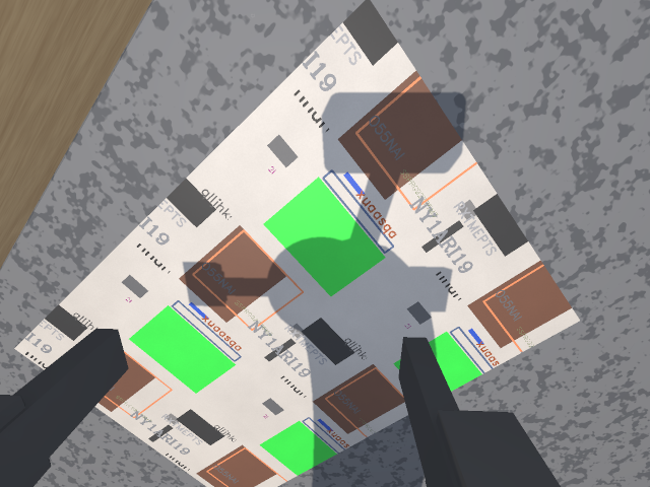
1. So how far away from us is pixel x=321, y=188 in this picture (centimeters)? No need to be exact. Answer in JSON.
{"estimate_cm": 16}
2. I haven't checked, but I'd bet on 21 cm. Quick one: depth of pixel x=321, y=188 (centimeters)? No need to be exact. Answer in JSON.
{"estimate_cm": 16}
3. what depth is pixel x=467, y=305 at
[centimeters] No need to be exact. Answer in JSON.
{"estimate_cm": 18}
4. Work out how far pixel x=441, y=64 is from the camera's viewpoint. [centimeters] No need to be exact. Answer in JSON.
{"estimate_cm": 14}
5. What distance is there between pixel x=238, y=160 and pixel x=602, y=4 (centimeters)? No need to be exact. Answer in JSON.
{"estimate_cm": 18}
